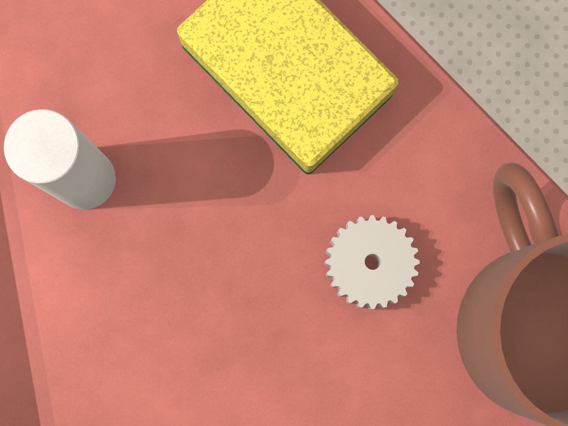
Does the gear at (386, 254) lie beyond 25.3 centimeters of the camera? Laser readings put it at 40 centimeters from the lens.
Yes
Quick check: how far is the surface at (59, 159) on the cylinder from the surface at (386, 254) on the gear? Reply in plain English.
The Euclidean distance from the surface at (59, 159) on the cylinder to the surface at (386, 254) on the gear measures 14 centimeters.
